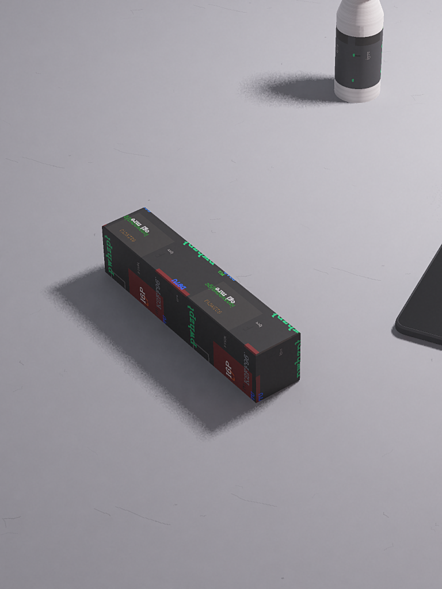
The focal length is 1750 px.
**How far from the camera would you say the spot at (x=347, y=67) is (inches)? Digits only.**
62.3

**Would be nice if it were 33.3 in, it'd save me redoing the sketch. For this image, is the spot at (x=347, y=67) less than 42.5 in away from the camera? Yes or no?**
No

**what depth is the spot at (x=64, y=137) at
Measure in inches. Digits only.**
61.7

